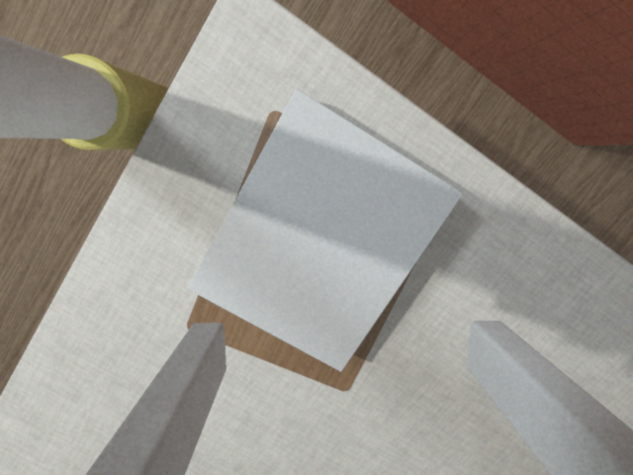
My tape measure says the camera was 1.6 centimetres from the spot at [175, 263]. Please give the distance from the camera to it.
About 42.9 centimetres, going by the photo. Is 1.6 centimetres a typo?
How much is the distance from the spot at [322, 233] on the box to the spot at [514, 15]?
About 70.9 centimetres.
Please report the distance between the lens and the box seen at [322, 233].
About 36.7 centimetres.
